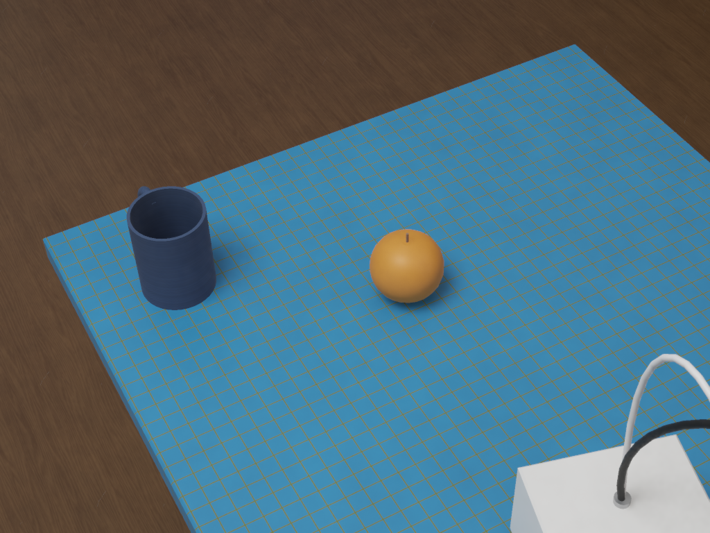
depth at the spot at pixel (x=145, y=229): 115 cm
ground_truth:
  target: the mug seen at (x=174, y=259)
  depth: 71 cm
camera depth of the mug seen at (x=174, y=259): 71 cm
